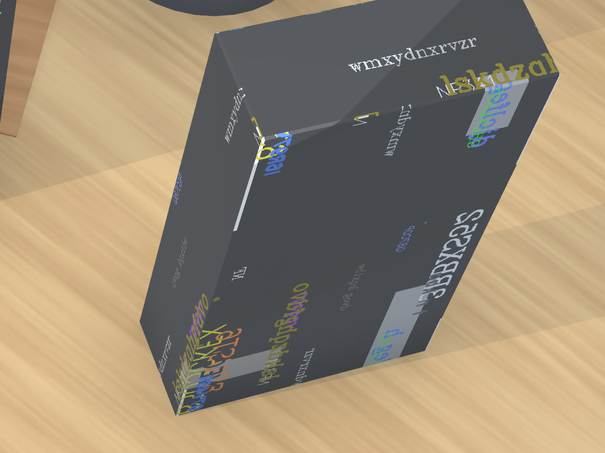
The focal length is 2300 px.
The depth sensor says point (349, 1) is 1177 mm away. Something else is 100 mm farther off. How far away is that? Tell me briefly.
Going by the figure you gave, it's 1277 mm.
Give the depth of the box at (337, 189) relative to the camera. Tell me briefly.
Depth: 901 mm.
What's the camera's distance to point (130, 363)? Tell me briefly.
1046 mm.
